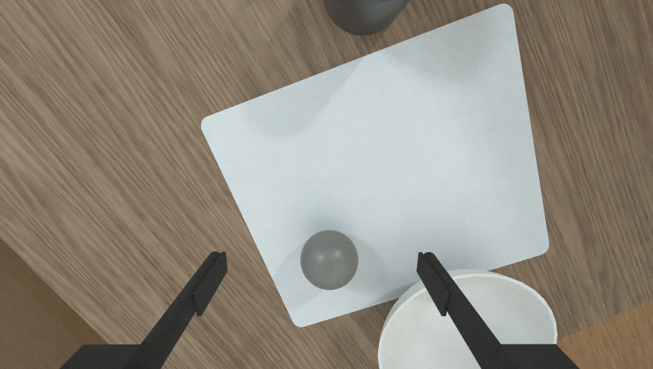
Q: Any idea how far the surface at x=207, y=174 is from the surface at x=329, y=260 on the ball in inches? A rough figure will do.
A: approx 6in
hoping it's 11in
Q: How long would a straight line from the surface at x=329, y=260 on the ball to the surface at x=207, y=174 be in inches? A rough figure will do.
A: Roughly 6in.
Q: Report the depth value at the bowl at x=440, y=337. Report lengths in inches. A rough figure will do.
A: Somewhere near 13in.
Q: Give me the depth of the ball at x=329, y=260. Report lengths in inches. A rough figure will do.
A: The ball at x=329, y=260 sits about 10in away.
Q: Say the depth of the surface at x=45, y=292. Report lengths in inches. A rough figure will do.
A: 19in.
